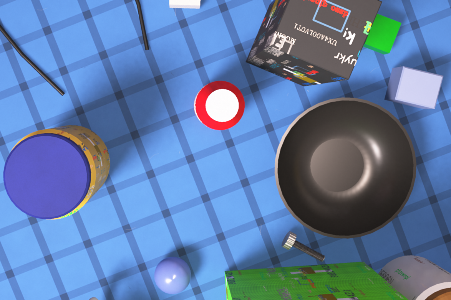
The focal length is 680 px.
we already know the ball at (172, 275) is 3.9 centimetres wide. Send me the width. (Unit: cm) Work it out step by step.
Physical size = 3.9 cm, as given
No estimate is needed, so the answer is 3.9 cm.
